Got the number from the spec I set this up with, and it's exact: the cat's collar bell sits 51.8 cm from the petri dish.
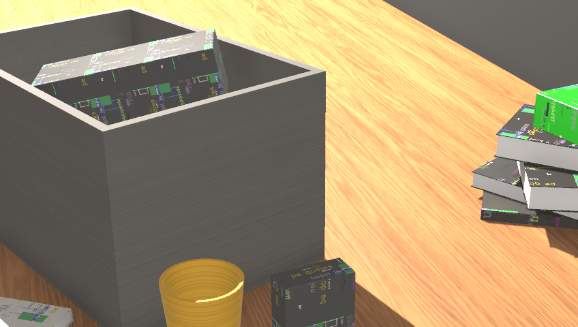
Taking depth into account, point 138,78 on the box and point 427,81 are 77.3 cm apart.
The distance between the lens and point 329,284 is 83.1 cm.
